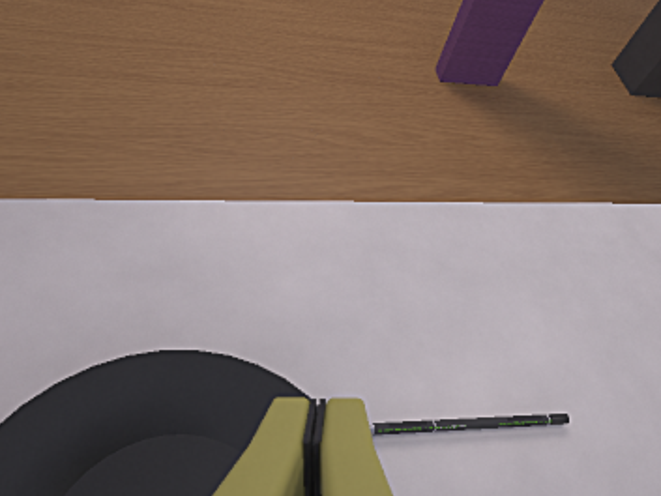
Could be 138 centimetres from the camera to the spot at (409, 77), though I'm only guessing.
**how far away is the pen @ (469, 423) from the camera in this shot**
about 30 centimetres

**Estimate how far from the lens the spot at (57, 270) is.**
about 32 centimetres

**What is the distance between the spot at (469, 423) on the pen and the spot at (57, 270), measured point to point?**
about 27 centimetres

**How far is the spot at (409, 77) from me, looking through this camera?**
about 182 centimetres

